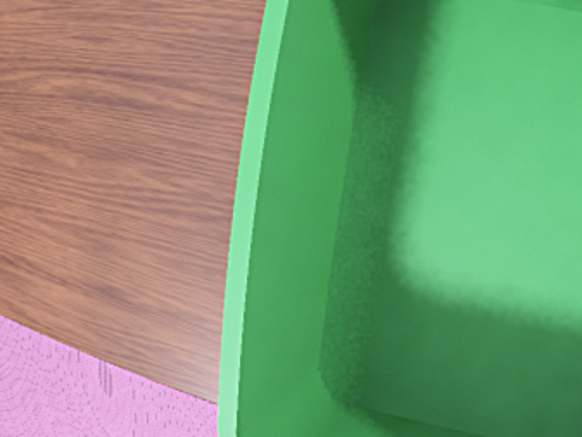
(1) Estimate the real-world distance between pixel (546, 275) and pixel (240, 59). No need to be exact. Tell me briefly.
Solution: The distance from pixel (546, 275) to pixel (240, 59) is 17 cm.
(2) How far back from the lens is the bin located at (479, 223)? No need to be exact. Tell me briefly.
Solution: Measured from the camera, the bin located at (479, 223) is 24 cm away.
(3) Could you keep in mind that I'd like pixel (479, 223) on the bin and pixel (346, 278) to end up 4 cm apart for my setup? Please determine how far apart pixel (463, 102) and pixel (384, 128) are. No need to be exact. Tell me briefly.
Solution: Going straight from pixel (463, 102) to pixel (384, 128) covers 4 cm.
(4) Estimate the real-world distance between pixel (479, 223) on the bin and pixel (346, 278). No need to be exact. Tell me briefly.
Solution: A straight line from pixel (479, 223) on the bin to pixel (346, 278) would be 6 cm long.
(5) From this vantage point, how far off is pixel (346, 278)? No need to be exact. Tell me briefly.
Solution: Pixel (346, 278) has a depth from the camera of 27 cm.
